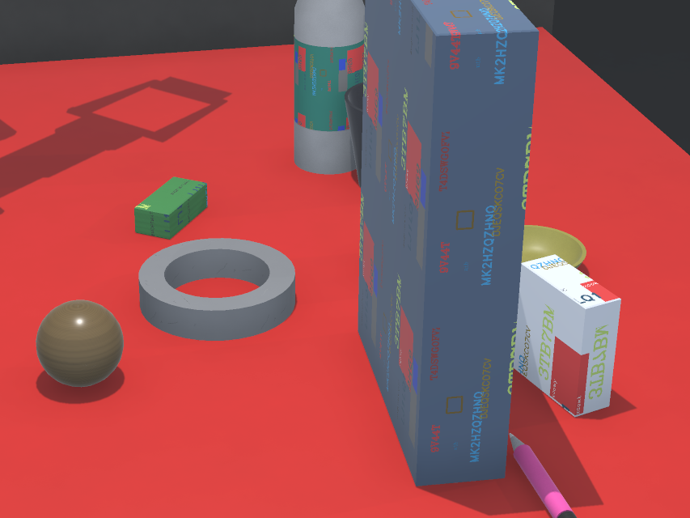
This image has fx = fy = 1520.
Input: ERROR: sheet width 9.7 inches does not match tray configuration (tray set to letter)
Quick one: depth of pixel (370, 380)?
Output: The camera is 39.9 inches from pixel (370, 380).
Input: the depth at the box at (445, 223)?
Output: 32.7 inches from the camera.
